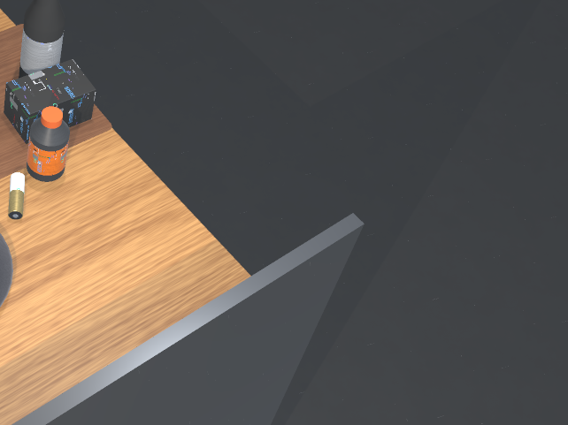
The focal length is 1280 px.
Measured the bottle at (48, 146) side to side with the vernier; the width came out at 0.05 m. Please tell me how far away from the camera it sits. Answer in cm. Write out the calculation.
Physical size = 5.0 cm (your figure)
Opposite edges: (29, 141), (67, 146)
Size in pixels = √((67 − 29)² + (146 − 141)²) = 38 px
Depth = focal length × physical size / size in pixels = 1280 × 5.0 / 38 = 168.4 cm
